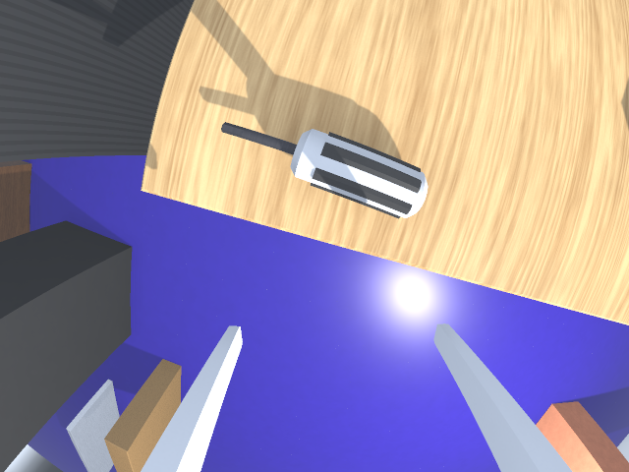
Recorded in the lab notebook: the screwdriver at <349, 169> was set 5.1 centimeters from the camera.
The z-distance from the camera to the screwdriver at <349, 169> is 5.1 centimeters.
